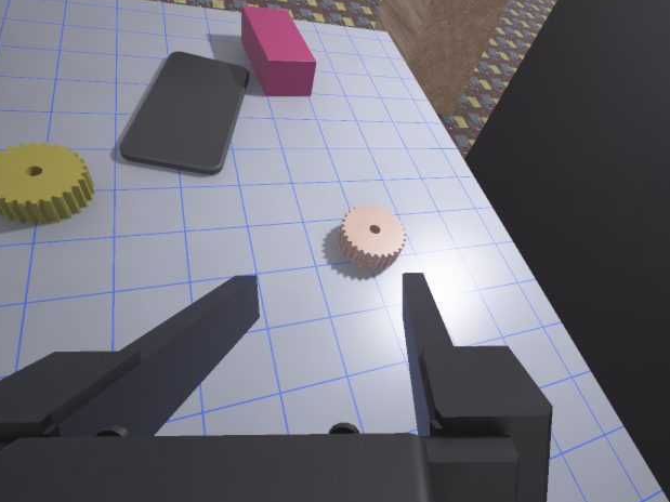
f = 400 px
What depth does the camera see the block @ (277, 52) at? approx. 372 millimeters
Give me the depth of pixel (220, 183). approx. 318 millimeters
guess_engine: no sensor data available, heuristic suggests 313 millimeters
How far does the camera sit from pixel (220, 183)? approx. 318 millimeters
